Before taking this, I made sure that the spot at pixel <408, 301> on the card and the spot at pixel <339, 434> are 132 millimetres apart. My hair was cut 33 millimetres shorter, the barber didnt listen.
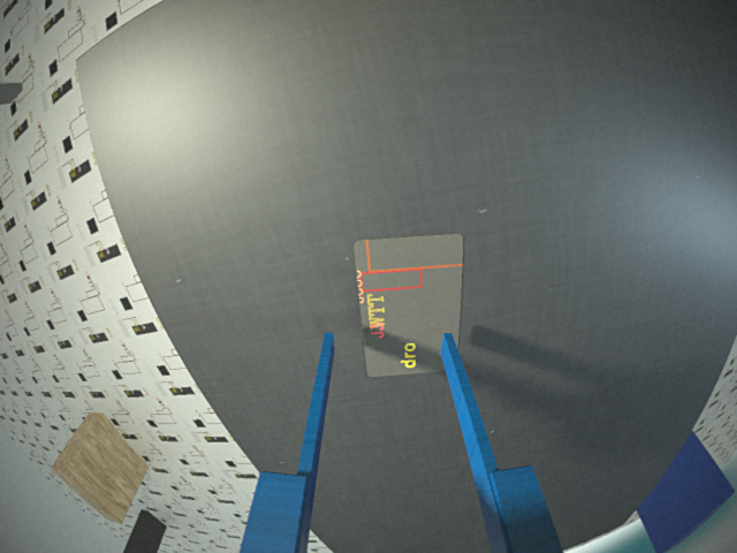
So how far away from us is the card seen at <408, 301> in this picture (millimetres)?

195 millimetres

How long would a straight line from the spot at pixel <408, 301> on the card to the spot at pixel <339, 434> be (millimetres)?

132 millimetres

